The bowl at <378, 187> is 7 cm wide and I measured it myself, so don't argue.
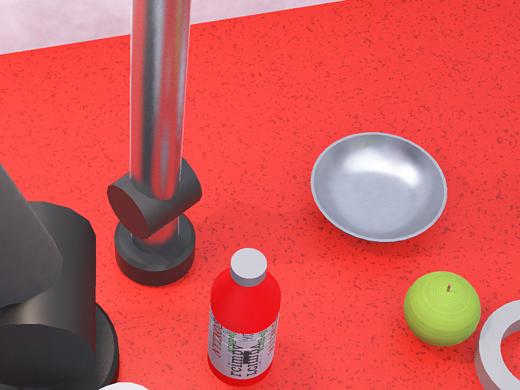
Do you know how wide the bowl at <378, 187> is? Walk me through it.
True span ≈ 7.0 cm (from the question)
So the width is 7.0 cm.
